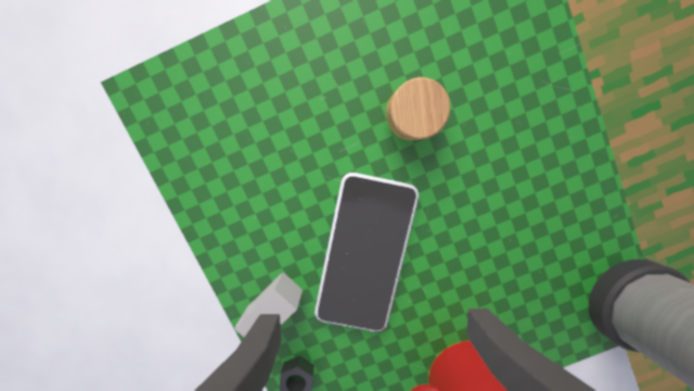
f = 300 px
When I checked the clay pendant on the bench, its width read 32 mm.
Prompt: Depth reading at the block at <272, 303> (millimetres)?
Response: 260

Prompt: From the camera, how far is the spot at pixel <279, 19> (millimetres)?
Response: 259

